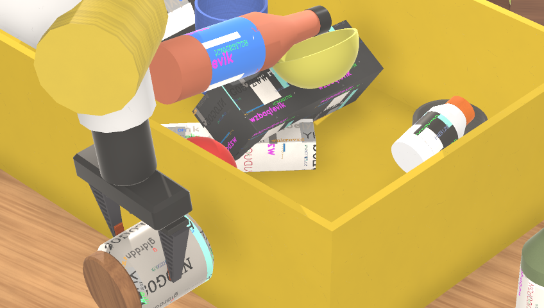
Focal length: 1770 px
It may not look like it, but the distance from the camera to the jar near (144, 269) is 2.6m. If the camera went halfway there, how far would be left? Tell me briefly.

That would be 1.3m.

